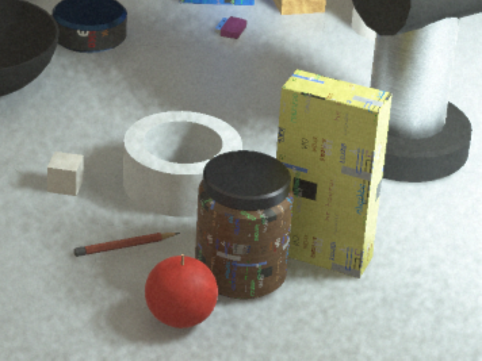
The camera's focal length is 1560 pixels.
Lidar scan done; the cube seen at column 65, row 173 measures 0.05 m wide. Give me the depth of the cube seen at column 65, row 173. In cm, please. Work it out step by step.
Real size = 5.0 cm (given)
Edges: (48, 171), (83, 176)
Apparent size = √((83 − 48)² + (176 − 171)²) = 35 px
Distance = focal length × real size ÷ apparent size = 1560 × 5.0 ÷ 35 = 222.9 cm
